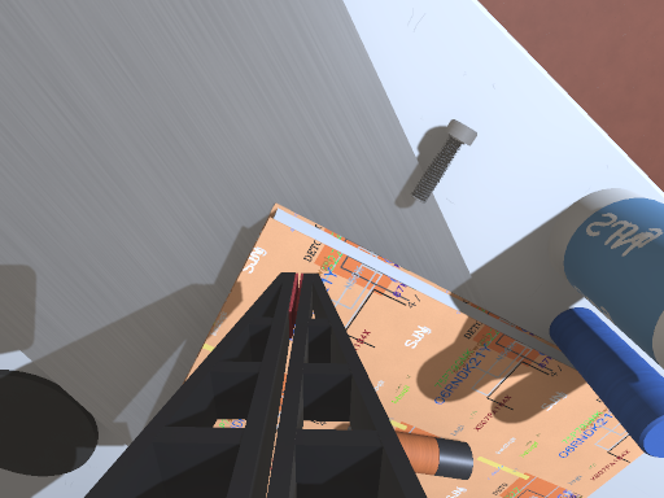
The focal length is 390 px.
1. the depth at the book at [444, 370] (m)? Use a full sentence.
The range from the camera to the book at [444, 370] is 0.2 m.
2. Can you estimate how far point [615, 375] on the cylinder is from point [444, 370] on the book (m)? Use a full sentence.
The straight-line distance between point [444, 370] on the book and point [615, 375] on the cylinder is 0.07 m.
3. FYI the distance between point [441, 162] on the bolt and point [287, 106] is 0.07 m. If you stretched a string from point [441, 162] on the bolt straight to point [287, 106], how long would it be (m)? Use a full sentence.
The straight-line distance between point [441, 162] on the bolt and point [287, 106] is 0.07 m.
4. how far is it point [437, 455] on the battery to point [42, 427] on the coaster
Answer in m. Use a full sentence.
The distance from point [437, 455] on the battery to point [42, 427] on the coaster is 0.24 m.
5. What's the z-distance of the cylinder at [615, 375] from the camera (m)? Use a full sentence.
Seen from the camera, the cylinder at [615, 375] lies at a depth of 0.17 m.
